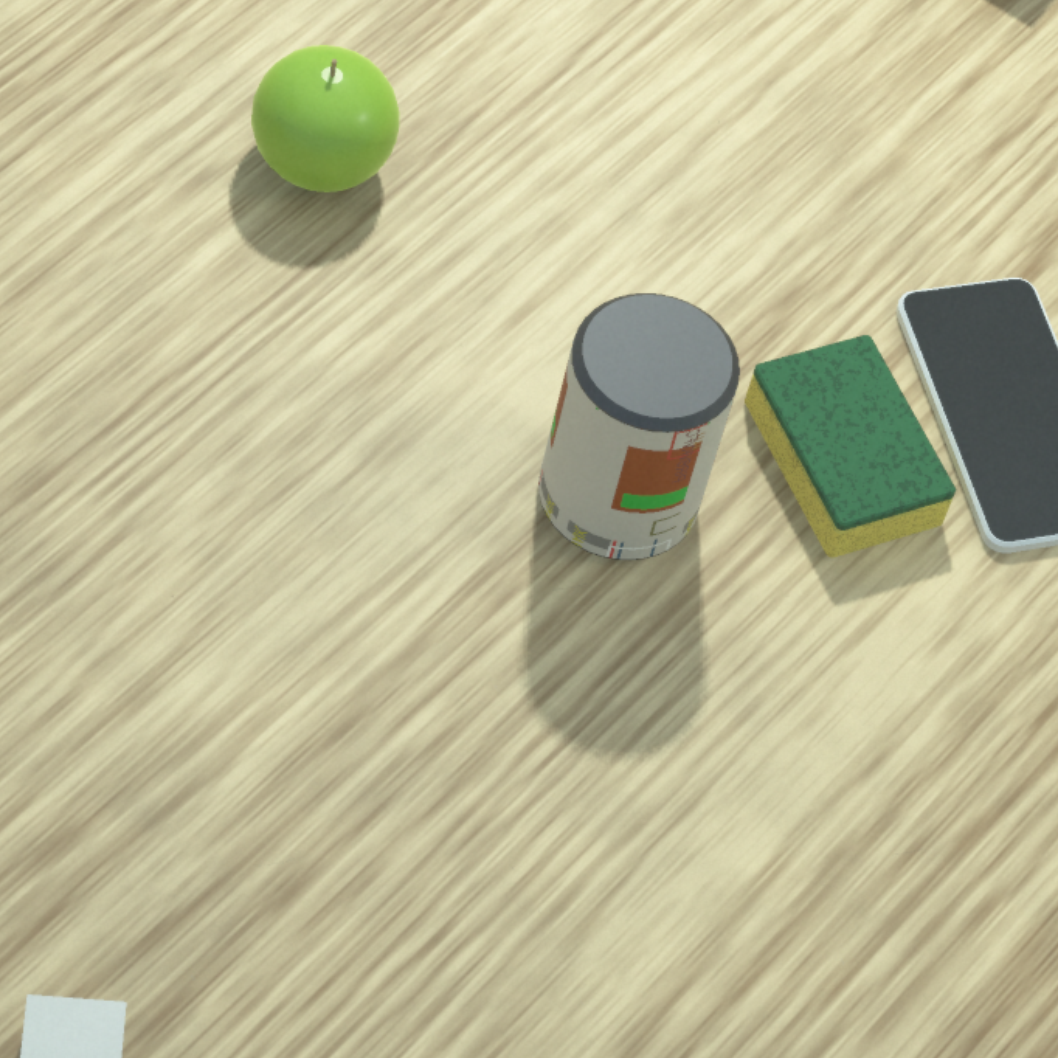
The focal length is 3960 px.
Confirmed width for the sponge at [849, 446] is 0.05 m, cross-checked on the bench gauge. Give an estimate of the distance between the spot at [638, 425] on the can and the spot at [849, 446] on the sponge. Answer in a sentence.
Between the spot at [638, 425] on the can and the spot at [849, 446] on the sponge, the distance is 0.11 m.

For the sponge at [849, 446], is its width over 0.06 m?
no

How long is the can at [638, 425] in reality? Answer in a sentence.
The overall length of the can at [638, 425] works out to 0.09 m.

